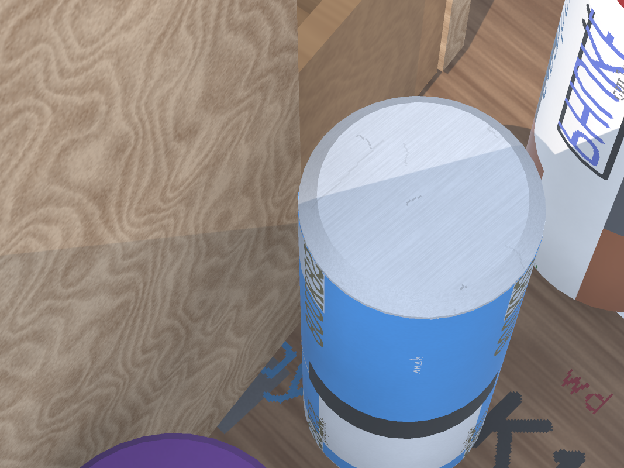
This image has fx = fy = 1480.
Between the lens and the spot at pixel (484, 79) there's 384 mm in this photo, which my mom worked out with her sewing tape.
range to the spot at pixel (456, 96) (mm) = 382
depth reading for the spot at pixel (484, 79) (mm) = 384
